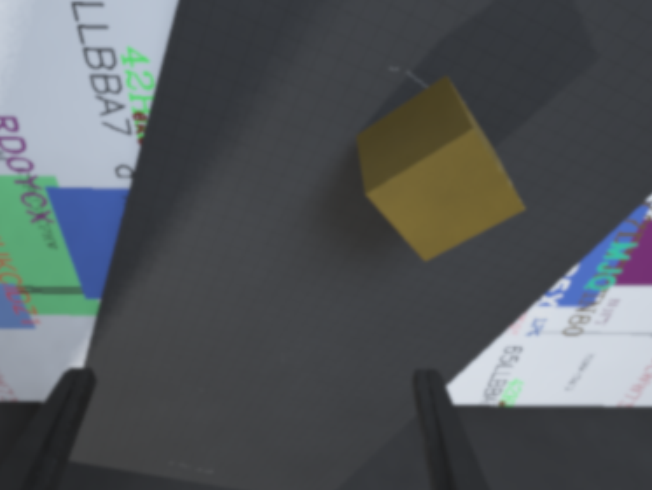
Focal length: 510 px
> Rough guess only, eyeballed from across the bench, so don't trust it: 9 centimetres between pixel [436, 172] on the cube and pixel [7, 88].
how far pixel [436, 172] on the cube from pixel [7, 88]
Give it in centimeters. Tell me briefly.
The distance is about 16.9 centimetres.
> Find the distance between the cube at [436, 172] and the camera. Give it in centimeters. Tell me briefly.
Its depth is about 17.9 centimetres.
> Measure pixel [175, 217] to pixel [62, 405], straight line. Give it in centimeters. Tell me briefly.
About 15.3 centimetres apart.
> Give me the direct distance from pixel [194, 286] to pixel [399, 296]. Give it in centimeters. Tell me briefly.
That's roughly 11.1 centimetres.
